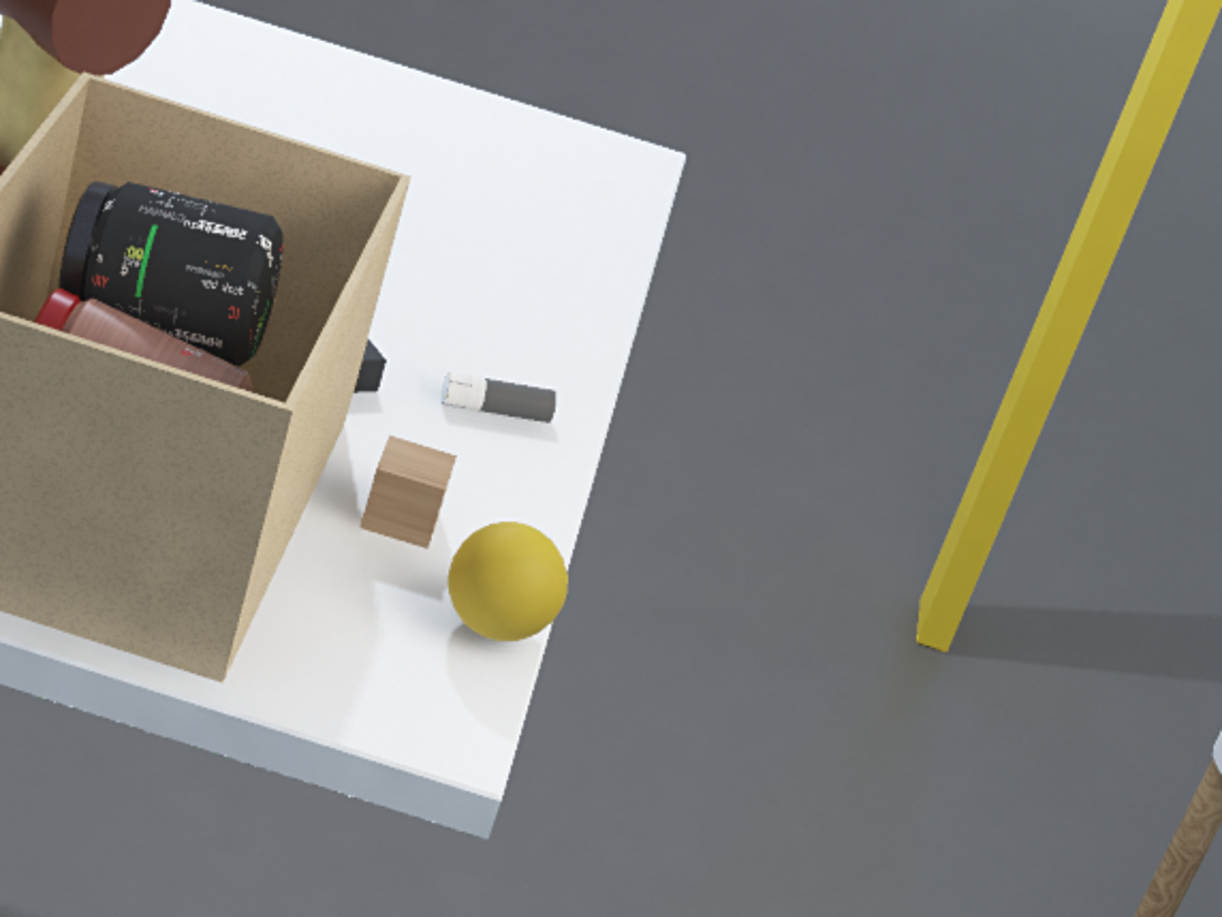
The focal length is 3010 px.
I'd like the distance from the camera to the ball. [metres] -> 1.64 m
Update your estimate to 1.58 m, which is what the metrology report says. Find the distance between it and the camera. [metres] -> 1.58 m
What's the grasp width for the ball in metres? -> 0.06 m
